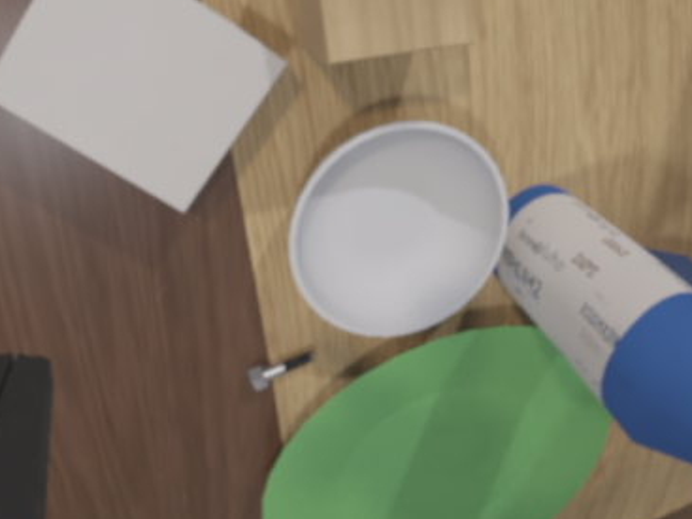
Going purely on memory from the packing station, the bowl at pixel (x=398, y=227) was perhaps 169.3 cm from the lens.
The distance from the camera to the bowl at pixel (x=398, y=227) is 33.2 cm.
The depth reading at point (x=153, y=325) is 32.9 cm.
